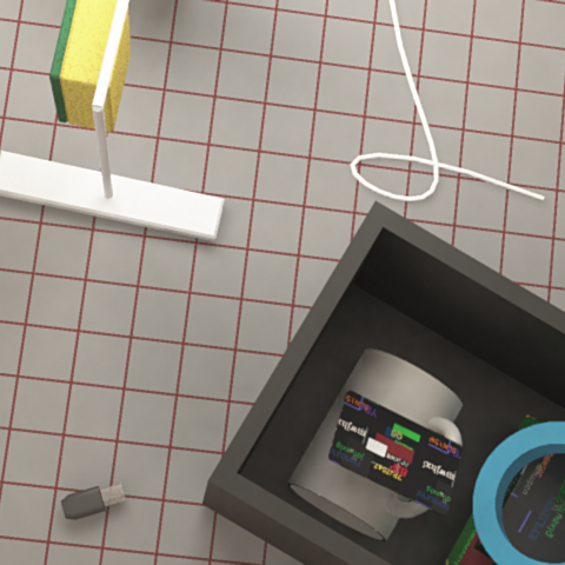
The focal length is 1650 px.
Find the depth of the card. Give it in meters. About 1.04 metres
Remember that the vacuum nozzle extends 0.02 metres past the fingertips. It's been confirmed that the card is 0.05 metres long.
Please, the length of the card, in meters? 0.05 metres
